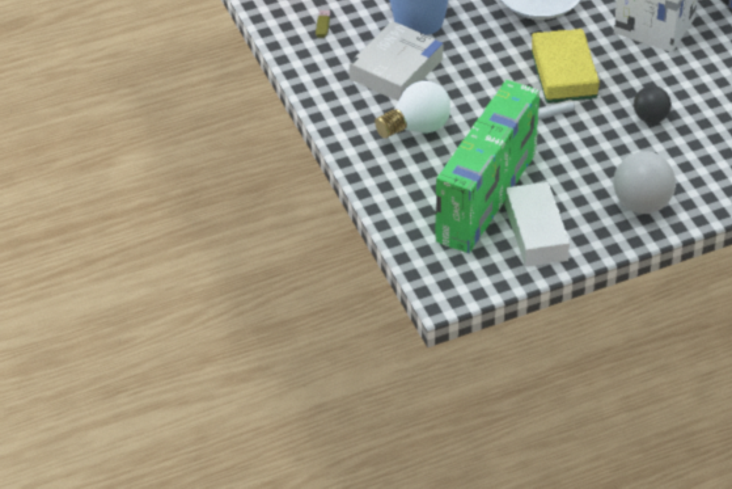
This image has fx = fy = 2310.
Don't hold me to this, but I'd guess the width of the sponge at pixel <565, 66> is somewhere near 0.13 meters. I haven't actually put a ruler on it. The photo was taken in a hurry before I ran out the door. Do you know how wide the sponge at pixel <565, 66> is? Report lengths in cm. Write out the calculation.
Depth ~ 261.6 cm
Endpoints: (538, 73), (590, 58)
Size in pixels = sqrt((590 - 538)**2 + (73 - 58)**2) = 54 px
Physical size = depth * size in pixels / focal length = 261.6 * 54 / 2310 = 6.1 cm
